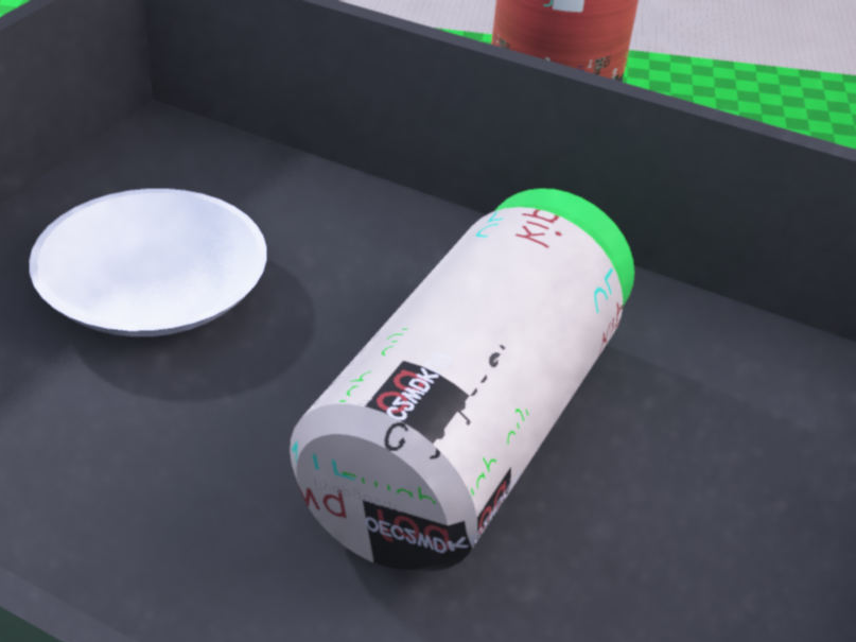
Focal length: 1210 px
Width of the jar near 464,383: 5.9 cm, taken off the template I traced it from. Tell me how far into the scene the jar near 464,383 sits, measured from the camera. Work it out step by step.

Actual size ≈ 5.9 cm, as given
Opposite edges: (387, 321), (550, 429)
Size in pixels = sqrt((550 - 387)^2 + (429 - 321)^2) = 196 px
Depth = focal length * actual size / size in pixels = 1210 * 5.9 / 196 = 36.4 cm
